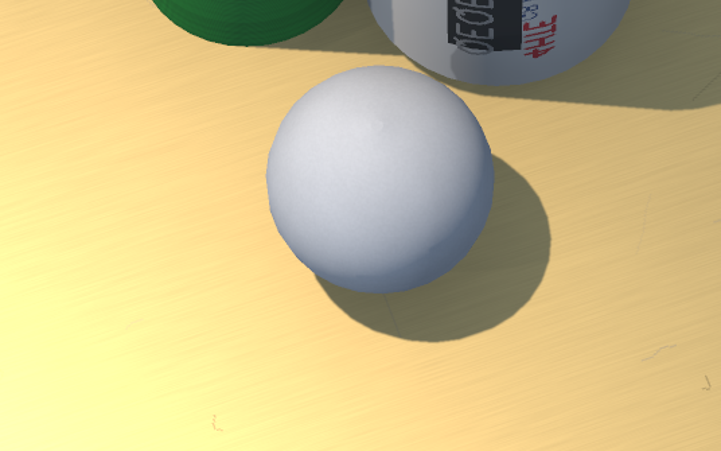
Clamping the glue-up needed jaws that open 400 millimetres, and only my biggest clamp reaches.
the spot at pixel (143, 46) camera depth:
918 millimetres
